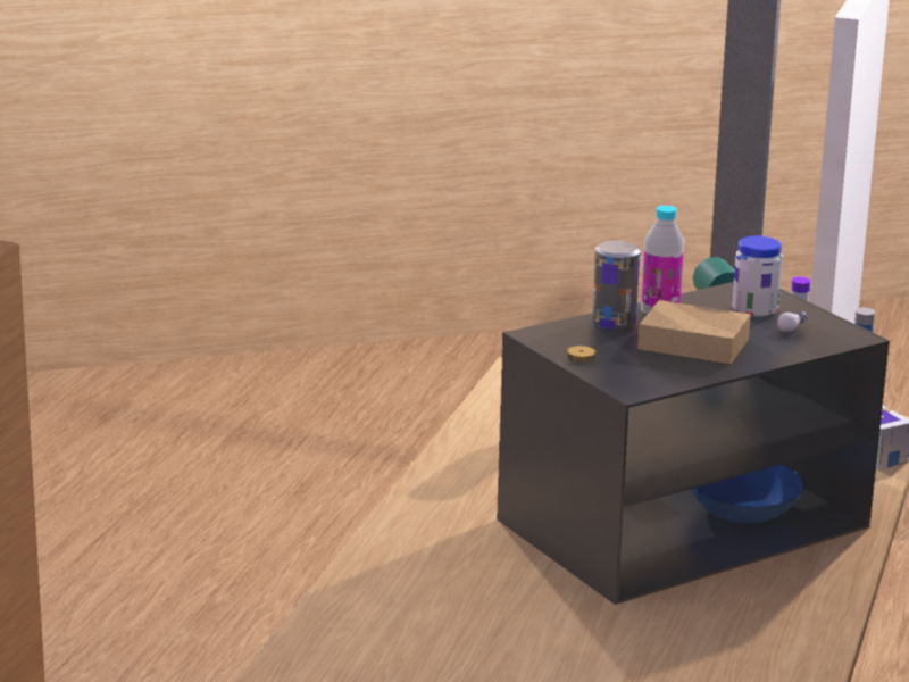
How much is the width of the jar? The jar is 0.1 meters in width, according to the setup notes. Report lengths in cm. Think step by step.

Real size ≈ 10.0 cm (from the question)
No estimate is needed, so the answer is 10.0 cm.
